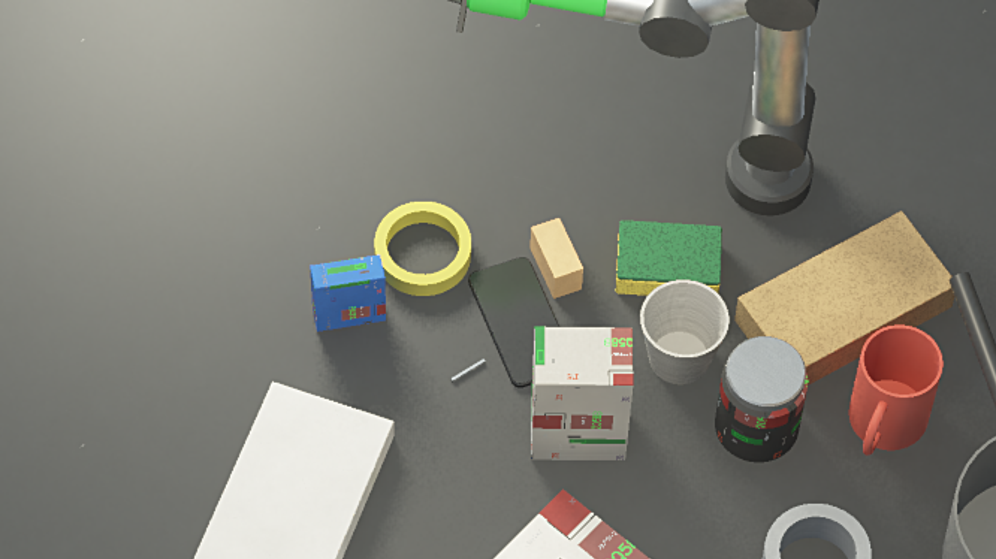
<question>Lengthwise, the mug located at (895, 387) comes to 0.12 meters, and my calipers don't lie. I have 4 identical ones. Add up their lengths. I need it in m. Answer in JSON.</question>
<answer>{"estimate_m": 0.48}</answer>
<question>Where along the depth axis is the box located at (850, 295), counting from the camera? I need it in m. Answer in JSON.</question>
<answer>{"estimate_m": 3.34}</answer>
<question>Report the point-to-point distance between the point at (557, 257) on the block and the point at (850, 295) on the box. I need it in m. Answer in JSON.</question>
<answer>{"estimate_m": 0.28}</answer>
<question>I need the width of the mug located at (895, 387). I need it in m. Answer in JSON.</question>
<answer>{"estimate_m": 0.07}</answer>
